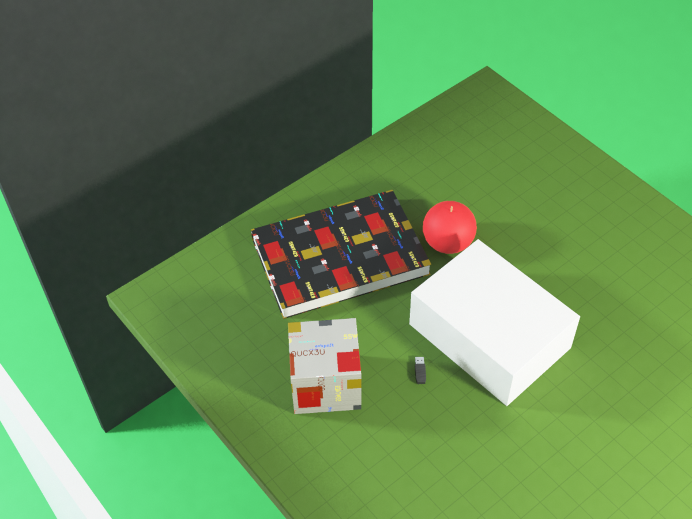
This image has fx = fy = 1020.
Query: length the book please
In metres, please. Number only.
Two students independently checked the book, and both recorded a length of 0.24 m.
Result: 0.24
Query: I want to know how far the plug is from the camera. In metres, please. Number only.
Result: 1.45
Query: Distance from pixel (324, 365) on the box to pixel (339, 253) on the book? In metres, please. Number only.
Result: 0.25
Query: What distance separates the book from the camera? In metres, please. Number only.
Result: 1.56
